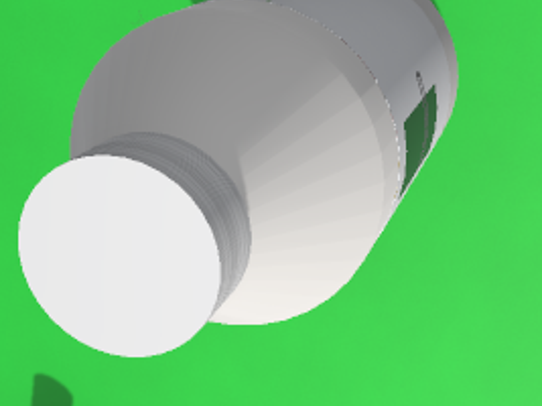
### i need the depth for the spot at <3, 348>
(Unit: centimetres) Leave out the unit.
32.8

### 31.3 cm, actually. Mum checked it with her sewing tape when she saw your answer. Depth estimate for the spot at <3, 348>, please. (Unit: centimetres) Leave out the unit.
31.3

